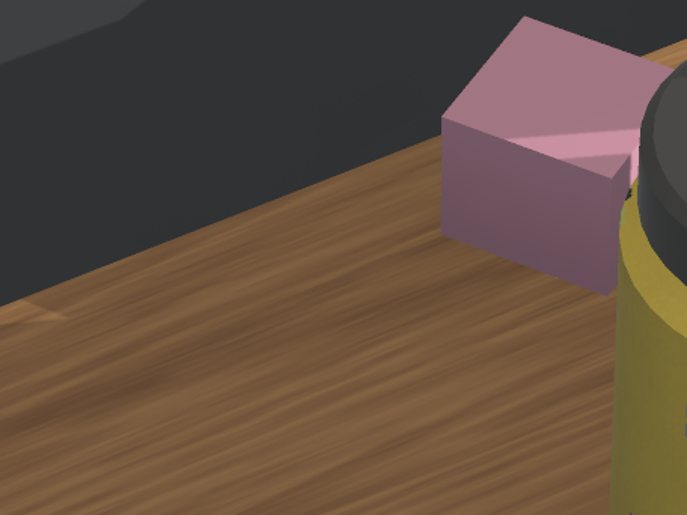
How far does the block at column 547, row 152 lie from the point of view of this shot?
Approx. 91 centimetres
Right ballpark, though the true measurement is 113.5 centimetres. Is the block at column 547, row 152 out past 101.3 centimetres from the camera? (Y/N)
Y
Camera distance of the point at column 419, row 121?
Approx. 187 centimetres
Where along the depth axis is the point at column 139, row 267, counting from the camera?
Approx. 116 centimetres
